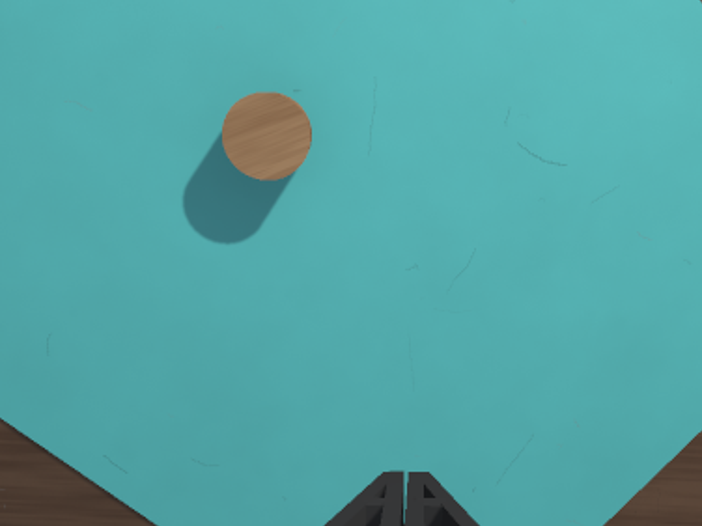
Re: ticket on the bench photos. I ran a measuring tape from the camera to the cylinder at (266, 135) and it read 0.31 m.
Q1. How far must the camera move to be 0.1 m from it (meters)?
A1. 0.21 m

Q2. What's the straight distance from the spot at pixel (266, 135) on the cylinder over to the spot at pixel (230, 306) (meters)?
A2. ~0.09 m

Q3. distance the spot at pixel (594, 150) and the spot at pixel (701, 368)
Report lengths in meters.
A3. ~0.14 m

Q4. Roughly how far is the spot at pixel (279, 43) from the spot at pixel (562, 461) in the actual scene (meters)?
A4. ~0.26 m

